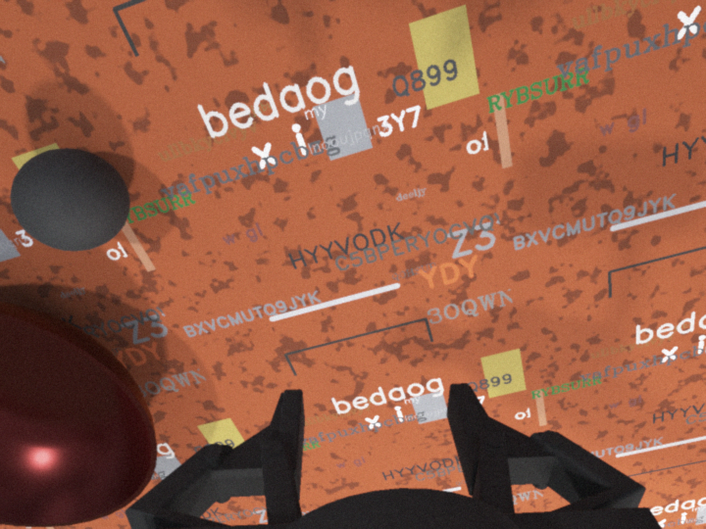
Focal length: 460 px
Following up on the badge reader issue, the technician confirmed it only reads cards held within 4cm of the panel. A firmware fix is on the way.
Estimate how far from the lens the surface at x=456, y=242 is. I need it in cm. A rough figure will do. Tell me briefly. Measured from the camera, the surface at x=456, y=242 is 23cm away.
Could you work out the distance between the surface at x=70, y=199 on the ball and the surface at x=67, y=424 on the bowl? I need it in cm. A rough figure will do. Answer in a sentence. A string stretched from the surface at x=70, y=199 on the ball to the surface at x=67, y=424 on the bowl would measure 18cm.
